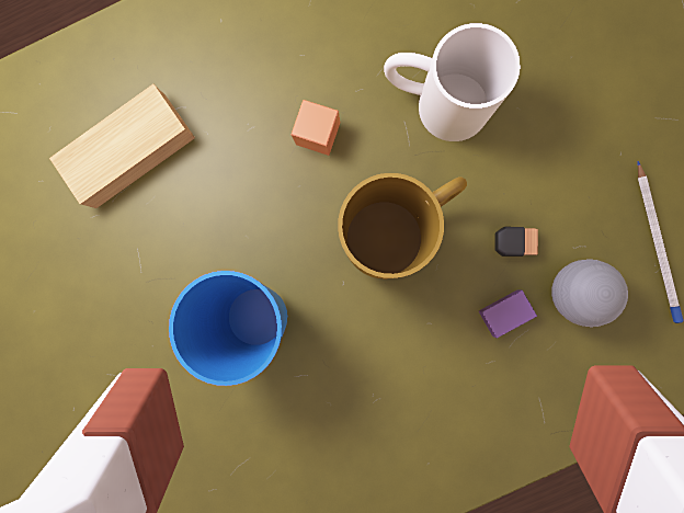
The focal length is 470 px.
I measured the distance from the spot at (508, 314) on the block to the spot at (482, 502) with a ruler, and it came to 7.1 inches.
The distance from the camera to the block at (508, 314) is 17.2 inches.
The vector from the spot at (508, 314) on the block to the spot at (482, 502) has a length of 7.1 inches.
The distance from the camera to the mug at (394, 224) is 18 inches.
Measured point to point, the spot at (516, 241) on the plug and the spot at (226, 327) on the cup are 11.3 inches apart.
